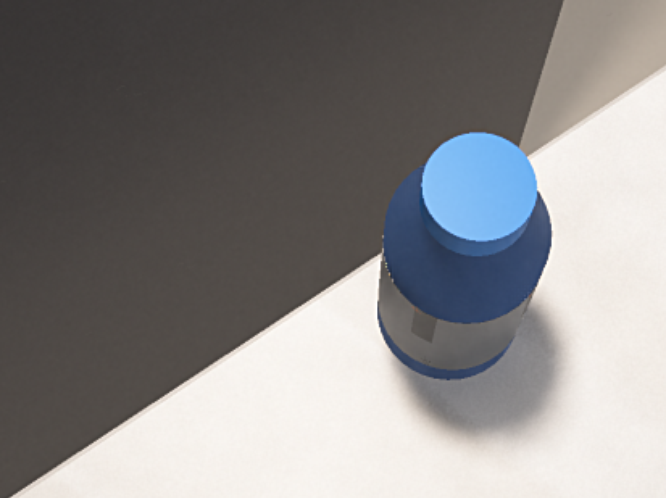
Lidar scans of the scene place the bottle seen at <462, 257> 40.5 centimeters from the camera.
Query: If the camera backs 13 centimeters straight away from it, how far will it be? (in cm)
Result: 53.5 centimeters
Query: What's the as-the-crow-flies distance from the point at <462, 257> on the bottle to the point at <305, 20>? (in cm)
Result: 33.5 centimeters
